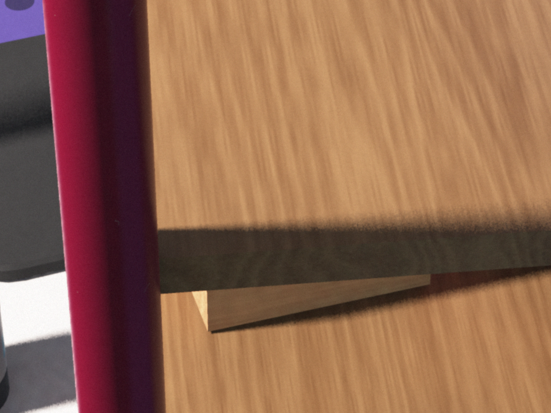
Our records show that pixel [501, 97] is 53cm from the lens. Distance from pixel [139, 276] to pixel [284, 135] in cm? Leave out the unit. 6
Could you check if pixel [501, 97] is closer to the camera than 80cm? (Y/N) Y
